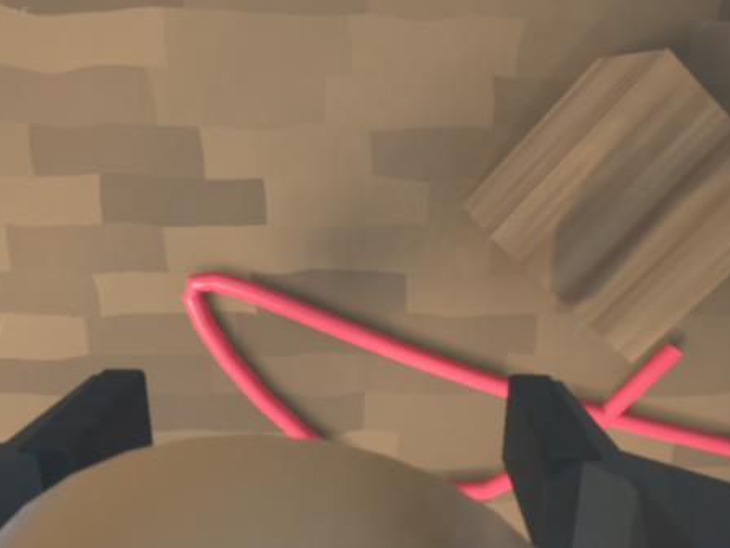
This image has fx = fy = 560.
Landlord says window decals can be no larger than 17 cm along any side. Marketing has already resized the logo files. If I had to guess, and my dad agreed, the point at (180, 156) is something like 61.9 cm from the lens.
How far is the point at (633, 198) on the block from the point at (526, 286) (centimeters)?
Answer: 4.9
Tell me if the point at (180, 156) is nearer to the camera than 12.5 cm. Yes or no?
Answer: No
